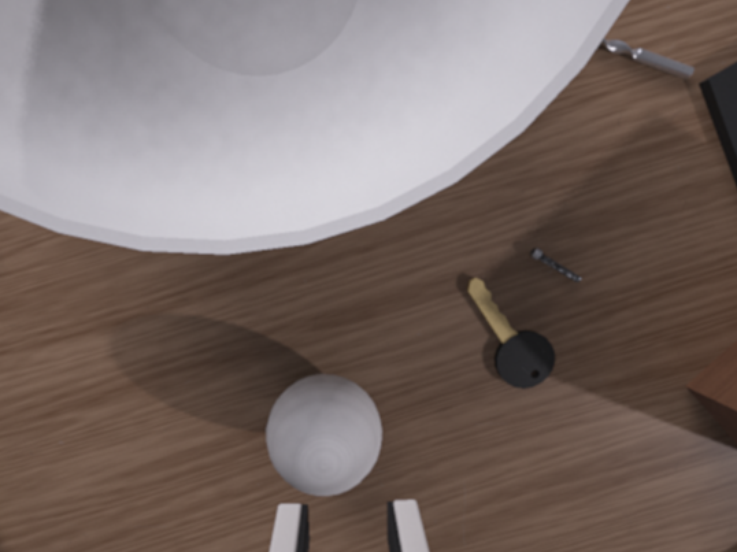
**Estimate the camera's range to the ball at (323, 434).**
0.14 metres

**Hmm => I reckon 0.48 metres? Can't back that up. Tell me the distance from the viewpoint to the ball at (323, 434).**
0.14 metres

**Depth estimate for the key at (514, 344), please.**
0.185 metres

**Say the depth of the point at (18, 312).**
0.164 metres

